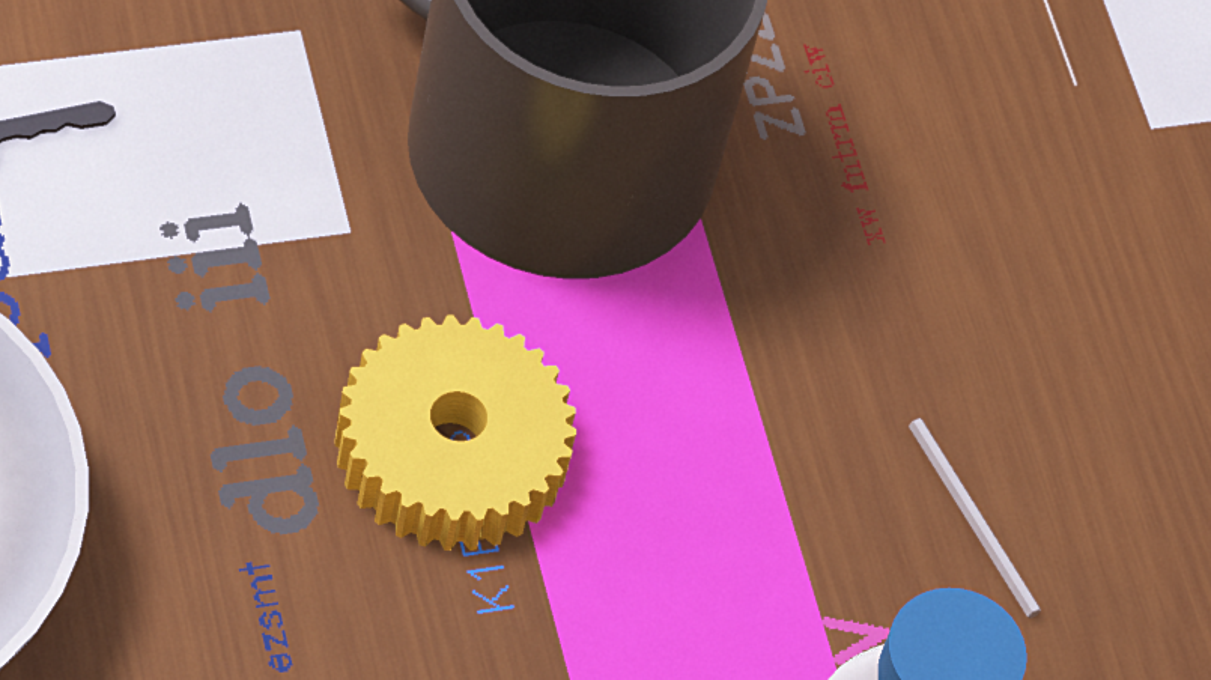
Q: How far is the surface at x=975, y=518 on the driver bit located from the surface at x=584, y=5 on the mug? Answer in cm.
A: 17.7
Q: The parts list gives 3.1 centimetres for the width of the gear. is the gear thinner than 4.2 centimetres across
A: yes
